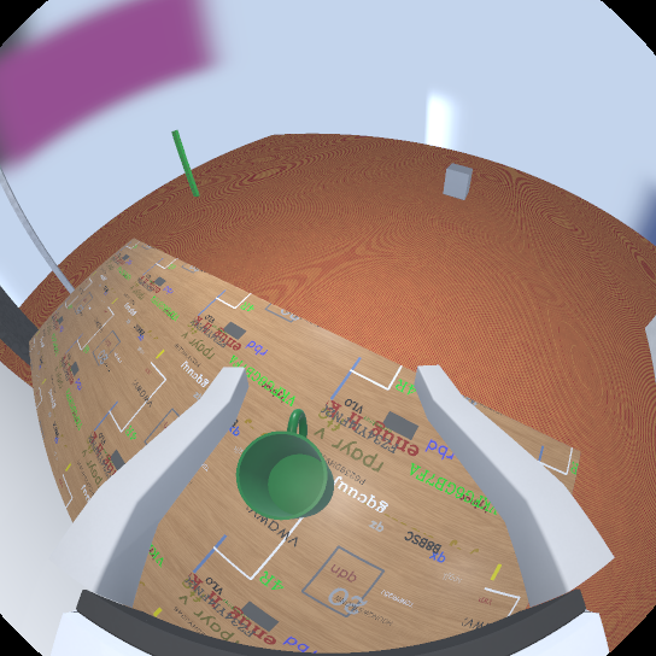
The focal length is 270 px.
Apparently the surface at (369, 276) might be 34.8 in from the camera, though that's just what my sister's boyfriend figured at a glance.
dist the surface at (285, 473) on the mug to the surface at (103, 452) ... 12.8 in
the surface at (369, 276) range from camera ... 55.9 in
